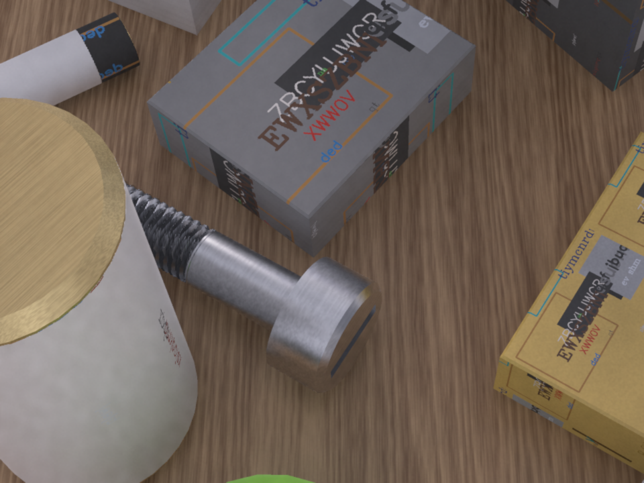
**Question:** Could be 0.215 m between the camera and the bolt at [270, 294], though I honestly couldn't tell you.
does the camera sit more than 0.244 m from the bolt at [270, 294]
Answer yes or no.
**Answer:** yes

